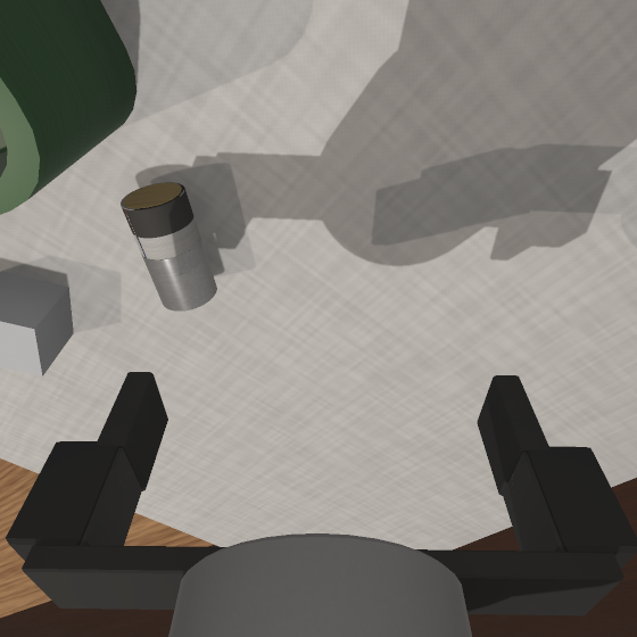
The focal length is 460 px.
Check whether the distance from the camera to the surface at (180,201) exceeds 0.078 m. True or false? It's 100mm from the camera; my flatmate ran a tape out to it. True
